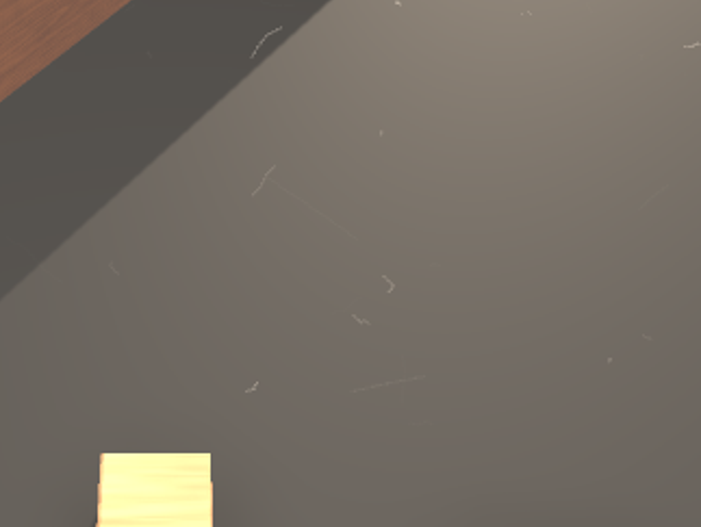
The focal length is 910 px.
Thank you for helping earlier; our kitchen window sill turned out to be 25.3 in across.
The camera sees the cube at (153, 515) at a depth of 12.5 in.
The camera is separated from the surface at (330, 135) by 19.2 in.
